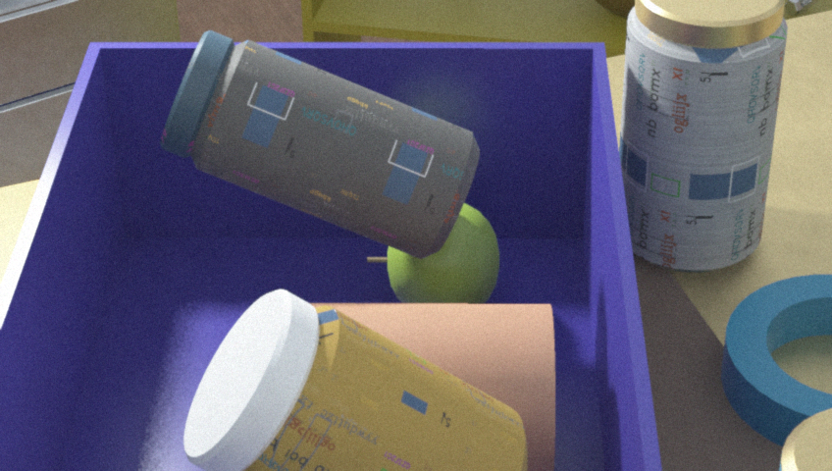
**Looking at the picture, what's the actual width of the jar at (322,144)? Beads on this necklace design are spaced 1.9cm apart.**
6.3cm.

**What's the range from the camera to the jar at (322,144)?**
77.3cm.

